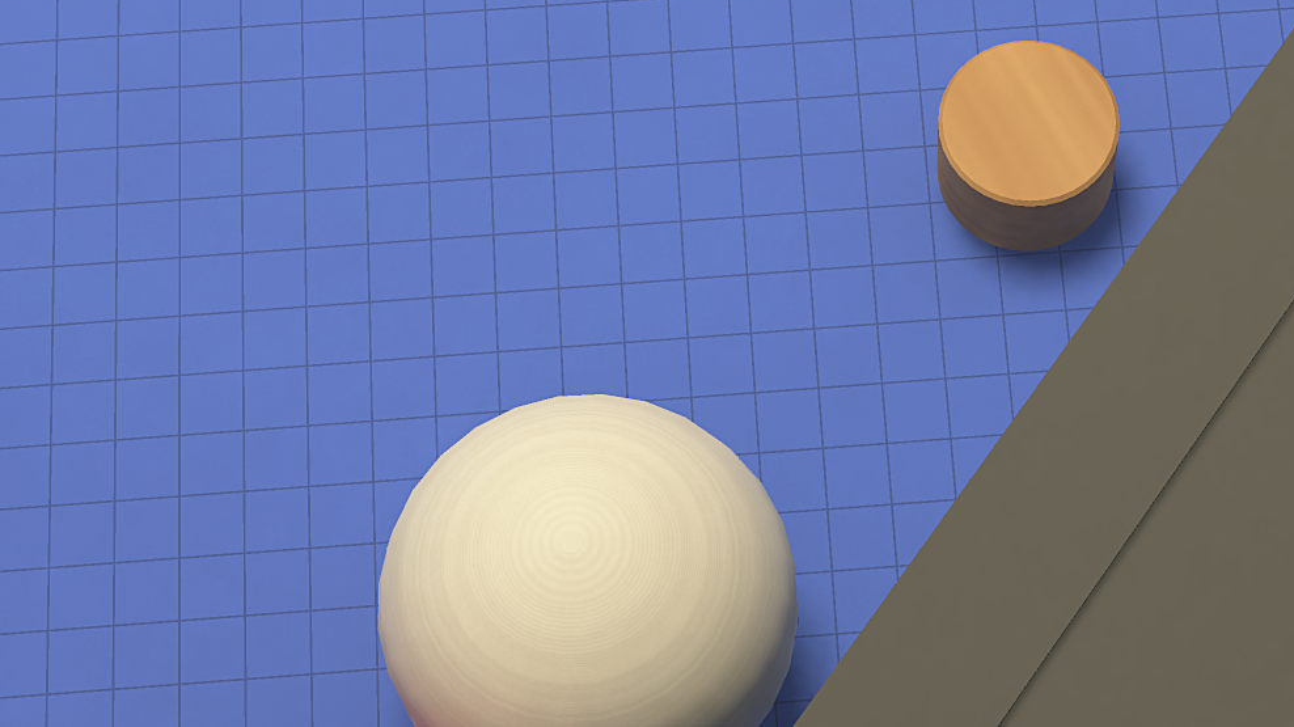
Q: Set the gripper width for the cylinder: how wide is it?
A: Approx. 3.1 centimetres
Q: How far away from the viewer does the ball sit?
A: Approx. 53.1 centimetres
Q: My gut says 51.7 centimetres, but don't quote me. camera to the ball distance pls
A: Approx. 53.1 centimetres
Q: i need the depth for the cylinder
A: Approx. 60.7 centimetres
